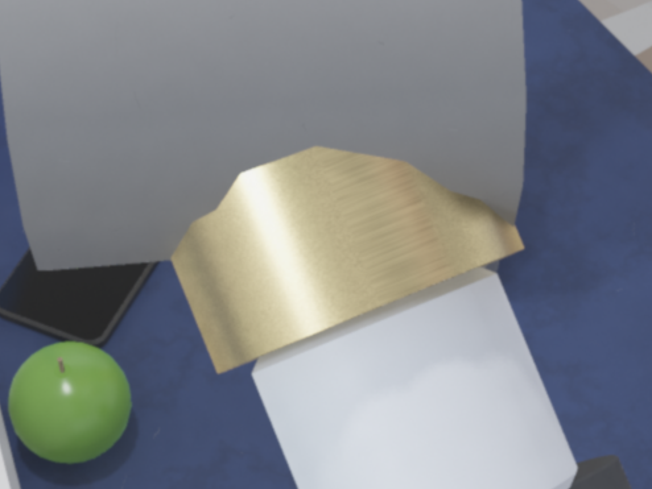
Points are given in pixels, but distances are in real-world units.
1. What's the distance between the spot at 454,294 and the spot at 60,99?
9.7 cm
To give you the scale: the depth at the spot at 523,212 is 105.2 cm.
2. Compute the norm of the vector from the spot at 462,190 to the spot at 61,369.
53.4 cm
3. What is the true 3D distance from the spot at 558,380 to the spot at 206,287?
58.5 cm
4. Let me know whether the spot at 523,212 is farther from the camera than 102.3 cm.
yes
